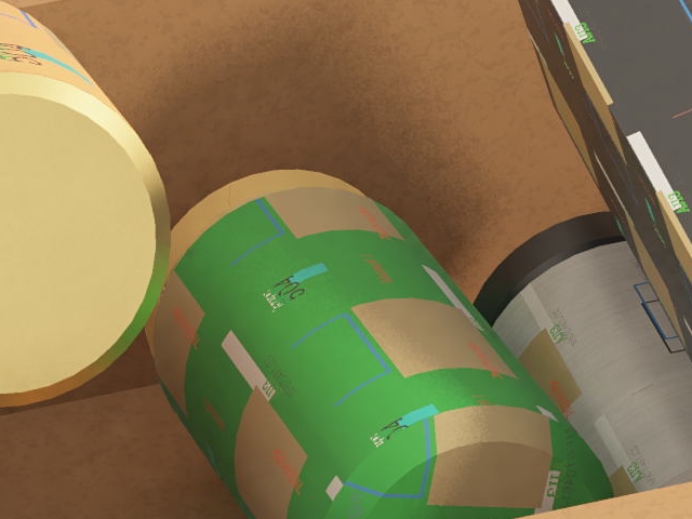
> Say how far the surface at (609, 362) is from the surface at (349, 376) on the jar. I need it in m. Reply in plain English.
roughly 0.07 metres
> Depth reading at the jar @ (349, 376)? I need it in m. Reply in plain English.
Depth: 1.27 metres.
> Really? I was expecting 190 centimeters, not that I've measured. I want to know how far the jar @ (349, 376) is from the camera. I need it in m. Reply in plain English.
Maybe 1.27 metres.
